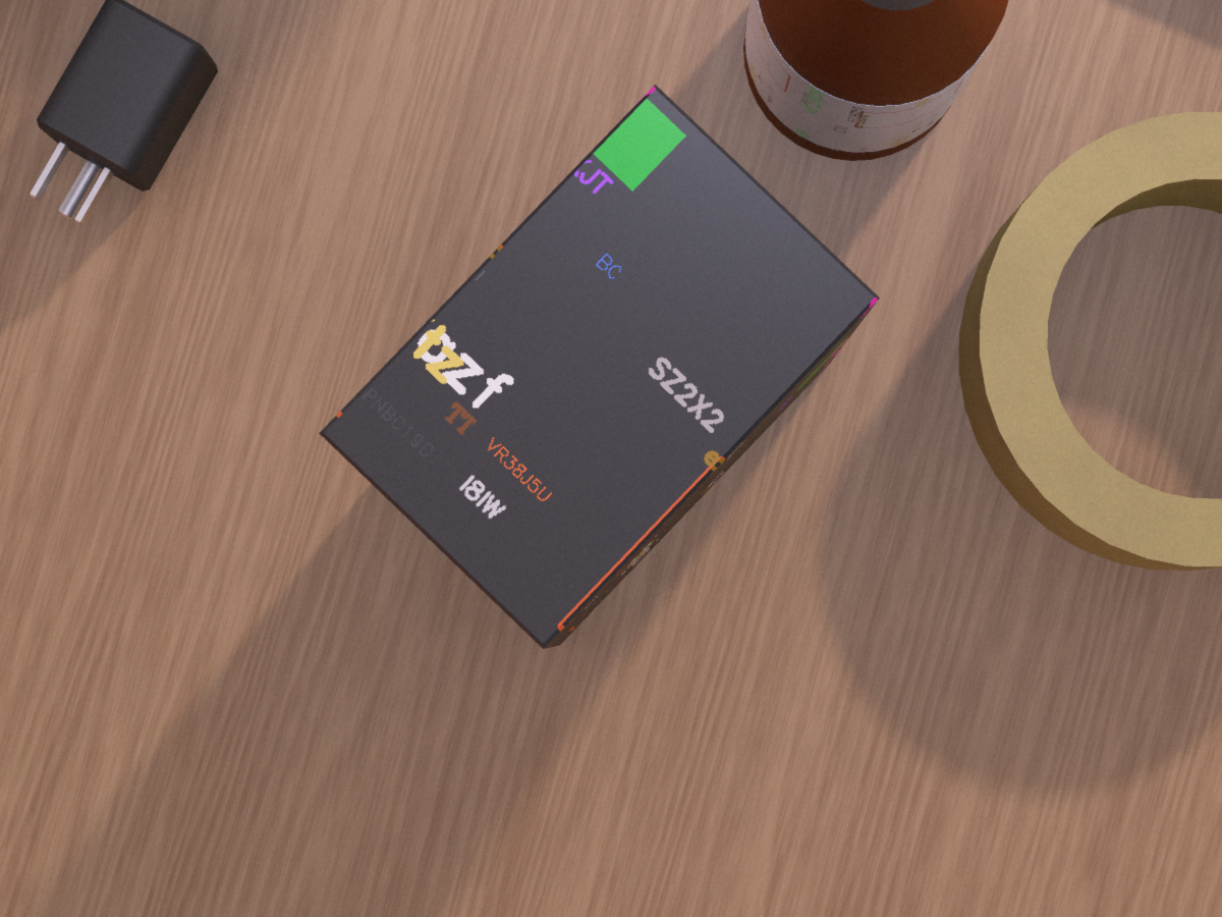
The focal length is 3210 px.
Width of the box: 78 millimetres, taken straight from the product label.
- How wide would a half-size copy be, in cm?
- 3.9 cm
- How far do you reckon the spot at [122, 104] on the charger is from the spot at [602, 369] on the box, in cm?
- 22.3 cm
